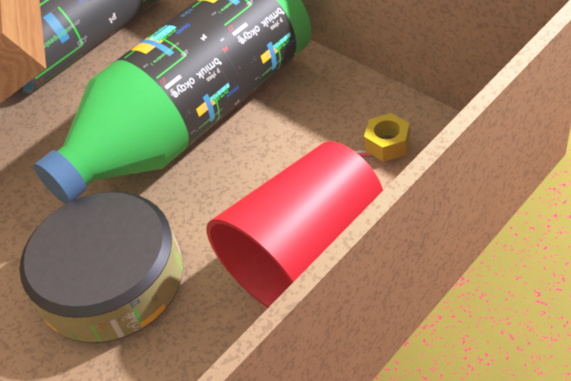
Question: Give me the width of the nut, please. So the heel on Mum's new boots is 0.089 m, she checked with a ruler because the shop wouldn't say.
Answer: 0.027 m.

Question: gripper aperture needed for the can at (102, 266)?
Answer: 0.082 m.

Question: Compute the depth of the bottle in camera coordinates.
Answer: 0.493 m.

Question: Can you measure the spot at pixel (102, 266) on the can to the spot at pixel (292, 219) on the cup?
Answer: 0.11 m.

